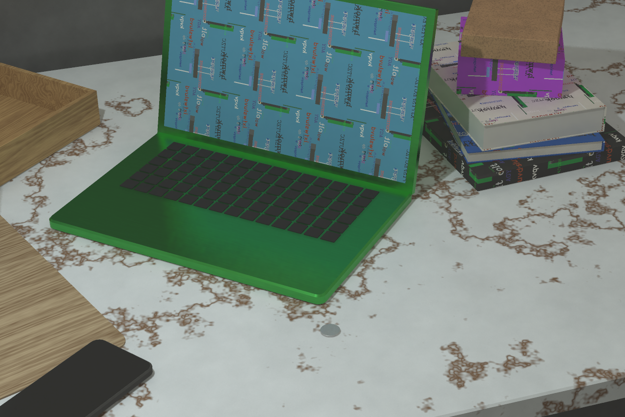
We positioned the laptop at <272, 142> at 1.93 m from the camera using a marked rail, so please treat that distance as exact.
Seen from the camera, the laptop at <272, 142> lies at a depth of 1.93 m.
